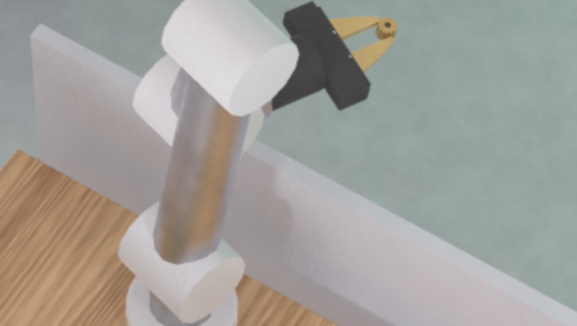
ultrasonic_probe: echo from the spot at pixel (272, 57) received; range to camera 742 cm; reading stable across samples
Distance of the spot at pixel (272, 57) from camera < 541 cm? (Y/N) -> N
